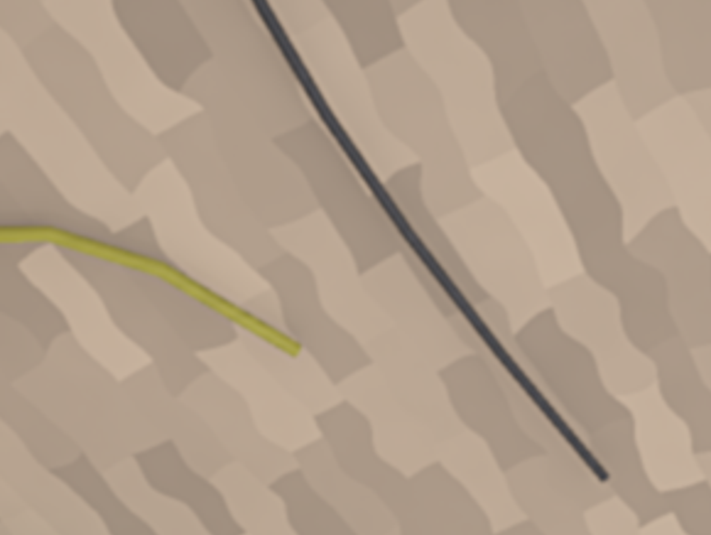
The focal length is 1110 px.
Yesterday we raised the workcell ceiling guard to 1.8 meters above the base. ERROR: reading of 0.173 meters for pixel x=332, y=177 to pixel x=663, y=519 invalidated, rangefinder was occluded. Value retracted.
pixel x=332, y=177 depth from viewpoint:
0.328 meters
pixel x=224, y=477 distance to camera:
0.383 meters
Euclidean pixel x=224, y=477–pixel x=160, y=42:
0.156 meters
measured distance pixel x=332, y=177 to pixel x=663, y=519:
0.182 meters
